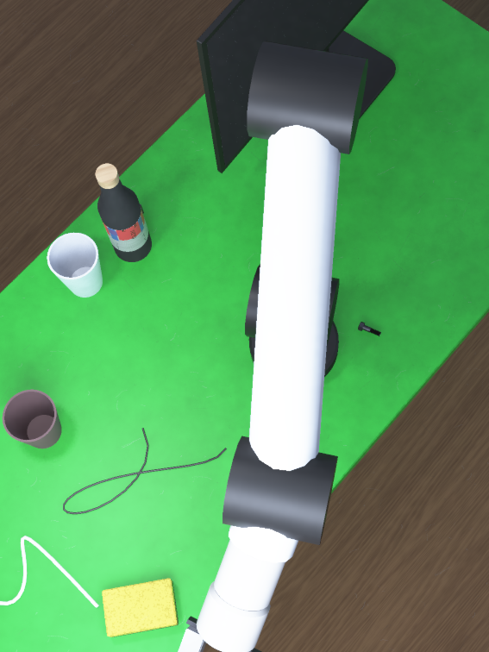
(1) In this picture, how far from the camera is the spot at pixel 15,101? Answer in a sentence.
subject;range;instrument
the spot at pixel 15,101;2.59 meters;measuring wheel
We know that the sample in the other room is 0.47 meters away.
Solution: That's 2.59 meters.
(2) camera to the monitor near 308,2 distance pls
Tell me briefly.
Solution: 1.46 meters from the camera.
